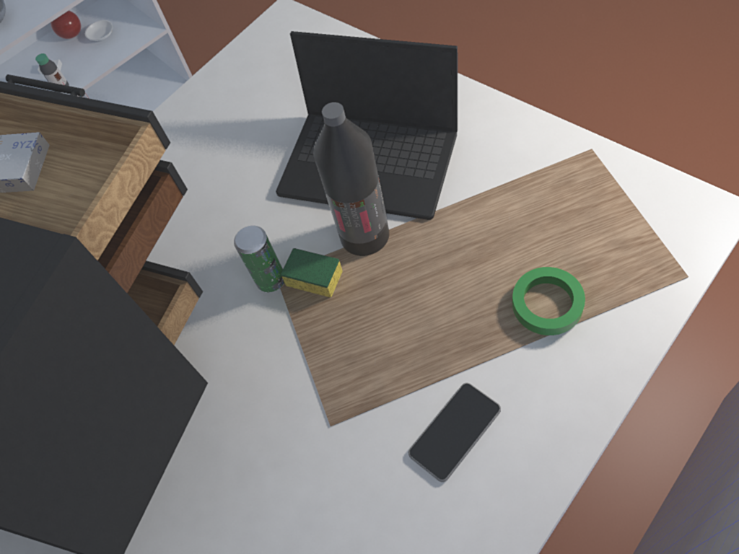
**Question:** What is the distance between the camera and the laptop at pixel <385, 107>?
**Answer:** 130 centimeters

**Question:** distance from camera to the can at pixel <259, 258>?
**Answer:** 109.7 centimeters

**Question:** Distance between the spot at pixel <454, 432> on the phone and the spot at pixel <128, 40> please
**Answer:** 155.2 centimeters

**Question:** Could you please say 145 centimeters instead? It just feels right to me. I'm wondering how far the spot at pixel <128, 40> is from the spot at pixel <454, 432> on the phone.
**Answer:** 155.2 centimeters

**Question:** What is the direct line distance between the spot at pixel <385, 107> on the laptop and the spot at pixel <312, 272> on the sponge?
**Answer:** 36.6 centimeters

